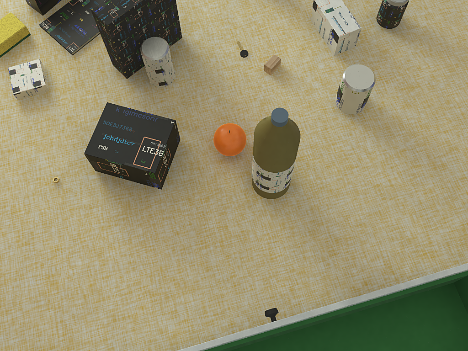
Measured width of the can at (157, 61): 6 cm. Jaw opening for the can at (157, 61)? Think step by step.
True span = 6.0 cm (from the question)
There's nothing to calculate: the width is 6.0 cm.
